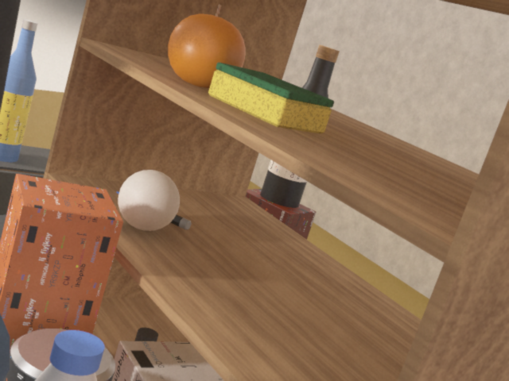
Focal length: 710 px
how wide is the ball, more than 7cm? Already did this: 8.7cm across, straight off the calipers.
yes
